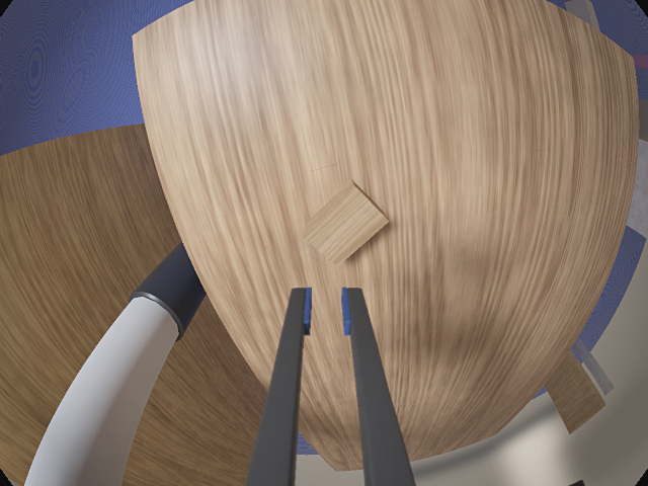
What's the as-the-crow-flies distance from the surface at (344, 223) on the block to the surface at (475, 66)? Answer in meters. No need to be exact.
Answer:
roughly 0.19 m
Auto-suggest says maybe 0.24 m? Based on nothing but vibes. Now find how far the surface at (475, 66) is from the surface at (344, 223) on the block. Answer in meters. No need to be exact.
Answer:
roughly 0.19 m
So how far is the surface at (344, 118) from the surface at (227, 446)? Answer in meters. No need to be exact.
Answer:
Looks like 1.01 m.
